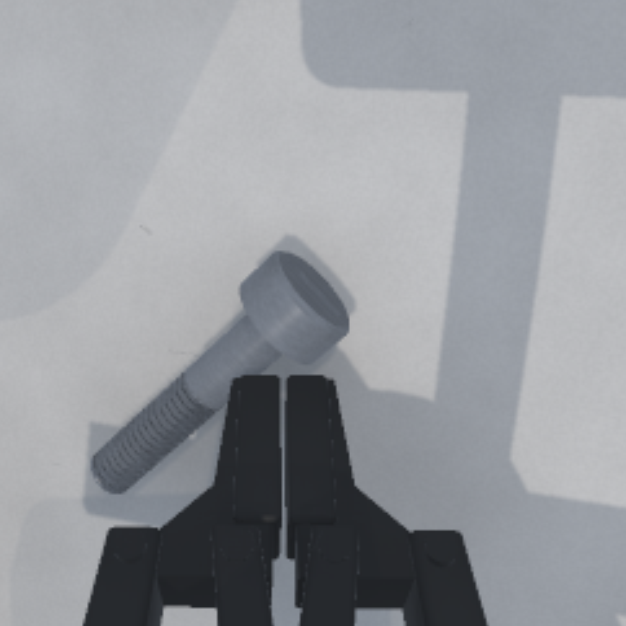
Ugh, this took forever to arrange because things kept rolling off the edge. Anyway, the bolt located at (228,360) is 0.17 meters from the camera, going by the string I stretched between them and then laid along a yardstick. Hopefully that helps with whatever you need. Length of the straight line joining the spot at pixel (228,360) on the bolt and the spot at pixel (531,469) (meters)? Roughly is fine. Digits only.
0.08
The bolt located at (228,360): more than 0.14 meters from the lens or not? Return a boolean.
true
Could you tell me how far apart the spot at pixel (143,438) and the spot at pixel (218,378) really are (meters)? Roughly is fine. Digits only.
0.03
